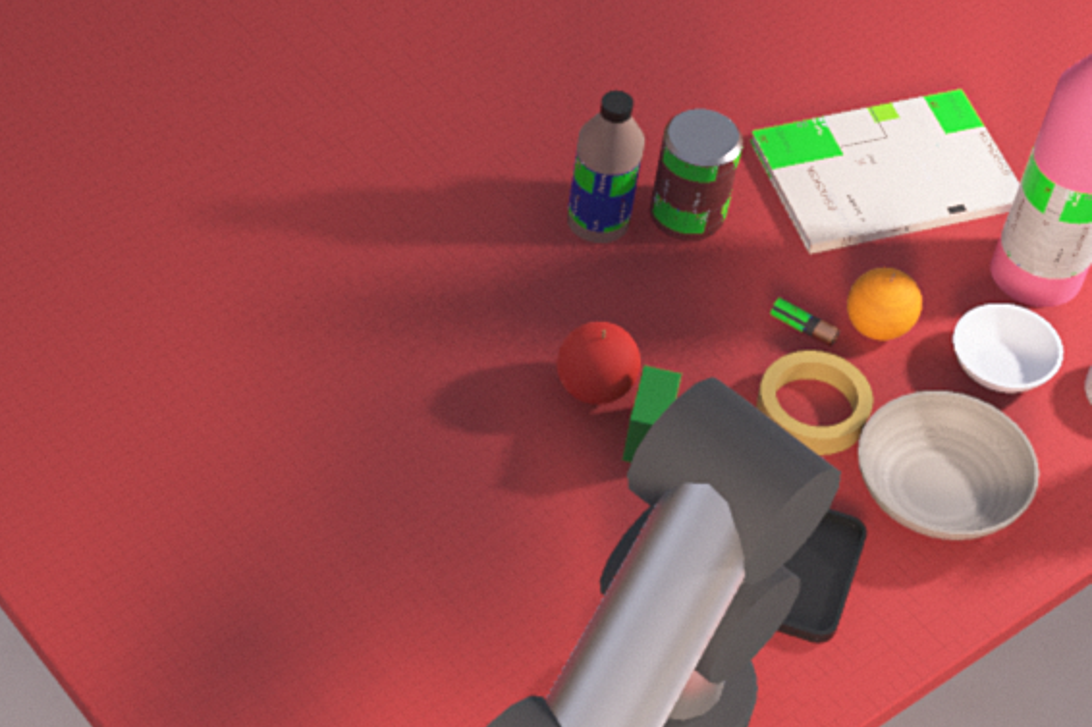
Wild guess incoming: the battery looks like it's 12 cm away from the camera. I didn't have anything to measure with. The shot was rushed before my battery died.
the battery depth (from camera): 222 cm.
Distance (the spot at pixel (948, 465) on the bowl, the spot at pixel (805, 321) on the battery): 20 cm.
